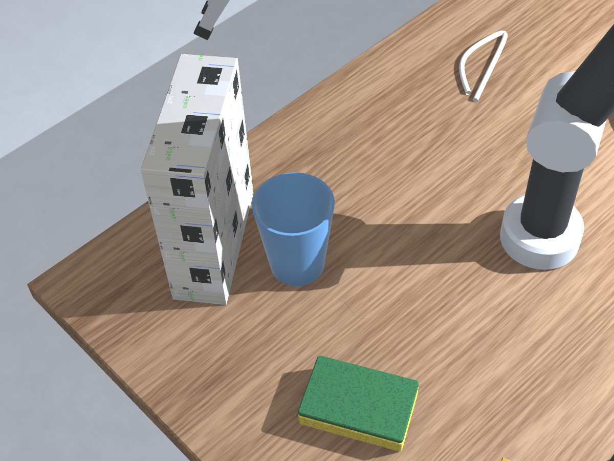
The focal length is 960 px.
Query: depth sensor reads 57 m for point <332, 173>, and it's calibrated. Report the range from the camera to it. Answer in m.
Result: Roughly 1.14 m. The 57 m figure must have the wrong number or unit.
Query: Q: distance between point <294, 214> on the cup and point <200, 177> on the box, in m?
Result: Around 0.195 m, point to point.
